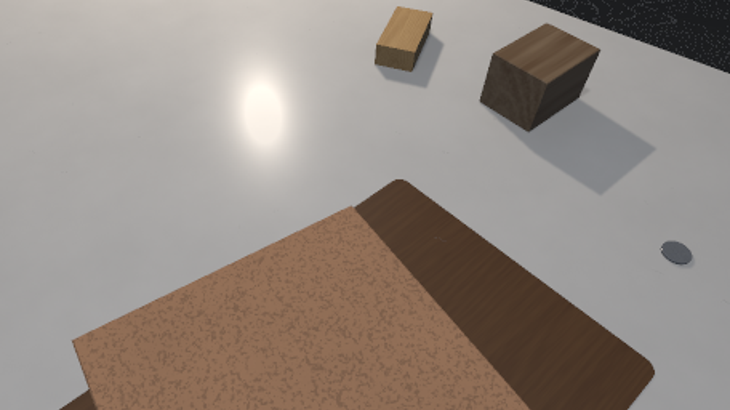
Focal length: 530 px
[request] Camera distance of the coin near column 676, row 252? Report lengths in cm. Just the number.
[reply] 38.2
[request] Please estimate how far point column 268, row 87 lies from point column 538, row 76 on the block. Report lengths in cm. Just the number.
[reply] 22.9
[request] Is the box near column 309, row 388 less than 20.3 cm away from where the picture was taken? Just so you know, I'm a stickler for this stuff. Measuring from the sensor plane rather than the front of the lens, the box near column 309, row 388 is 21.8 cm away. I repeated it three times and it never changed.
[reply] No
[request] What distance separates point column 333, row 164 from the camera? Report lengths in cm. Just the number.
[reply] 46.1
